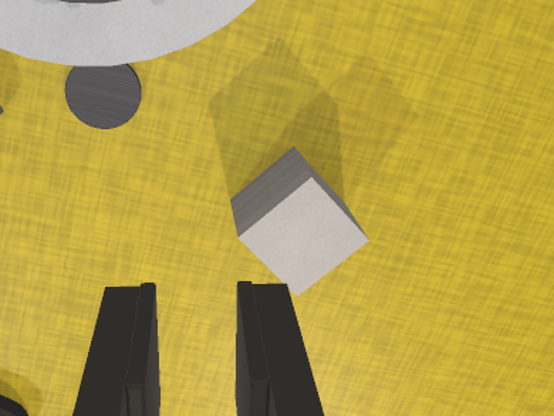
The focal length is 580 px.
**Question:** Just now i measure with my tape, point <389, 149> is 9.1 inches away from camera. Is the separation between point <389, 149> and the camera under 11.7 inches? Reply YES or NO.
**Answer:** YES

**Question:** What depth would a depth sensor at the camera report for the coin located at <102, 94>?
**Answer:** 7.9 inches

